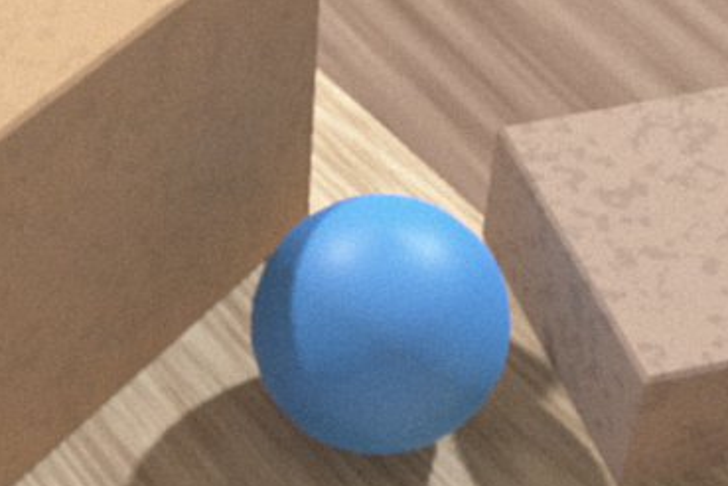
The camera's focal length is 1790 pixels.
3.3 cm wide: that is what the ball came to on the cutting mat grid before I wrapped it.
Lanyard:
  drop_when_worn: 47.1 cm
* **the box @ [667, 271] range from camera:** 23.6 cm
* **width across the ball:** 3.3 cm
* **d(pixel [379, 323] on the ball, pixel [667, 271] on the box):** 4.4 cm
